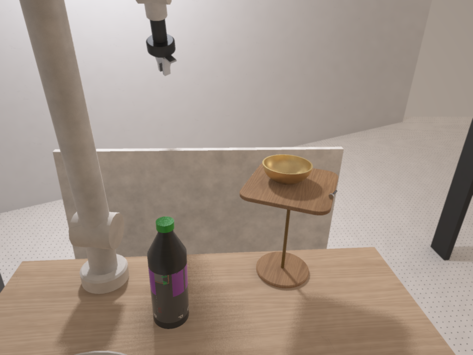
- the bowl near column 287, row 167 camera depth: 29 inches.
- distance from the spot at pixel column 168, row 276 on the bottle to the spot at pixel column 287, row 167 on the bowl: 12.9 inches.
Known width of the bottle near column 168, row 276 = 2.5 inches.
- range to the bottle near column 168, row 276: 22.5 inches.
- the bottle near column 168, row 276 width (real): 2.5 inches.
